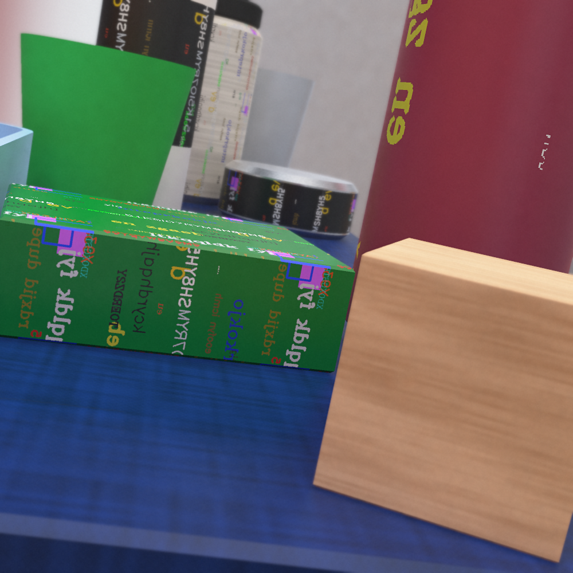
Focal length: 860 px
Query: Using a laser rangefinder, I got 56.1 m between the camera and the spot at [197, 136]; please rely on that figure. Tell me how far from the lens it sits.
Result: Roughly 56.1 centimetres. The 56.1 m figure must have the wrong number or unit.
